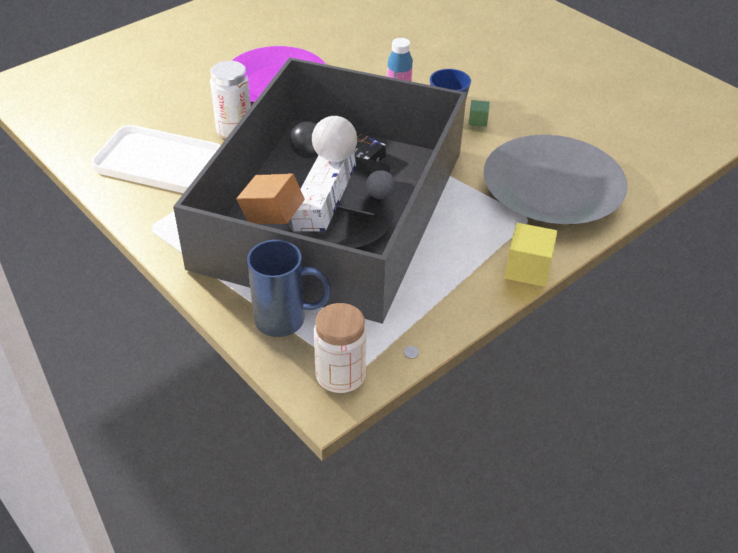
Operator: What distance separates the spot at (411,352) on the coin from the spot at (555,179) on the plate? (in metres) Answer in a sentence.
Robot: It's about 0.437 meters.
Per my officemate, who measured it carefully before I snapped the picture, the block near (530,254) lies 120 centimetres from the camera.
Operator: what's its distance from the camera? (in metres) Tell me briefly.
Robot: According to the information above, 1.2 meters.
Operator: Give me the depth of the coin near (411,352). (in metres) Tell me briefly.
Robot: 1.144 meters from the camera.
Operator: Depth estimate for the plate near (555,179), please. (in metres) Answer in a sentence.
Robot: It's 1.398 meters away.
